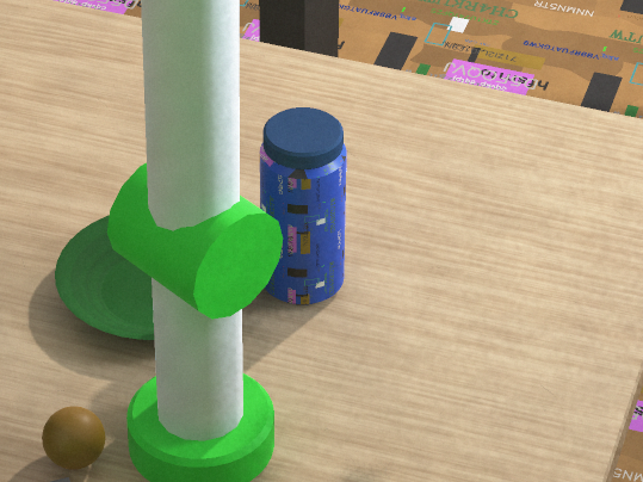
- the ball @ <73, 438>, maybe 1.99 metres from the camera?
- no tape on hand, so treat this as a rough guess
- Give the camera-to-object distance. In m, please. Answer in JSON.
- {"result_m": 1.63}
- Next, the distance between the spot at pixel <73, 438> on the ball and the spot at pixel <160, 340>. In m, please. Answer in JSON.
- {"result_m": 0.1}
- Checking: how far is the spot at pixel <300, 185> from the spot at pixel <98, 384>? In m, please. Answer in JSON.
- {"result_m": 0.2}
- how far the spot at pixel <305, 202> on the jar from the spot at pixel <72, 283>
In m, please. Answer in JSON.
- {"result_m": 0.19}
